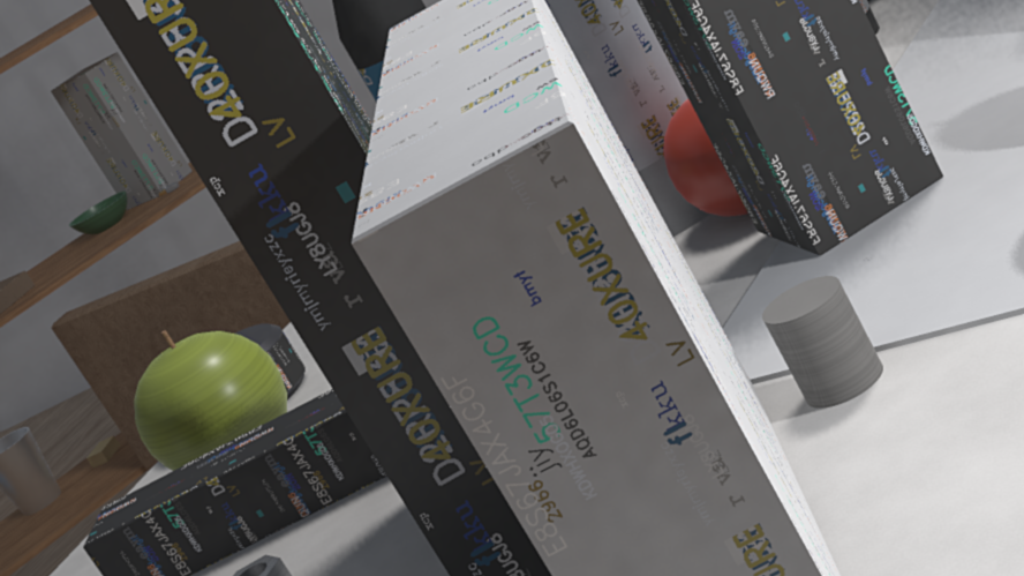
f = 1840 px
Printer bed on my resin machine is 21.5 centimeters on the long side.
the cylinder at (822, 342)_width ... 3.1 centimeters
